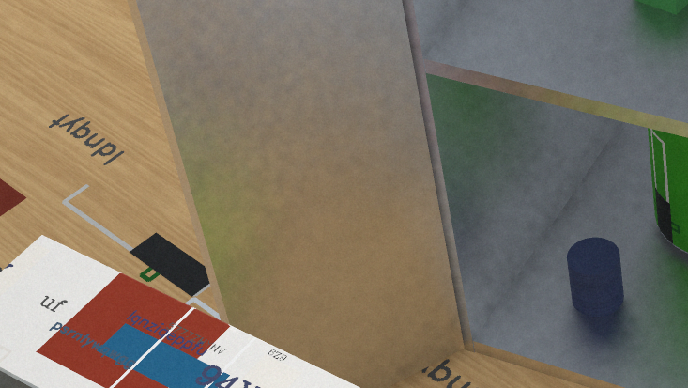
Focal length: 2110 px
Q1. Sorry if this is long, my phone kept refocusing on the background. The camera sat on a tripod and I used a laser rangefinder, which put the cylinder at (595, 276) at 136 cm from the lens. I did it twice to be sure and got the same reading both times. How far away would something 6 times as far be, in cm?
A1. It works out to 816 cm.

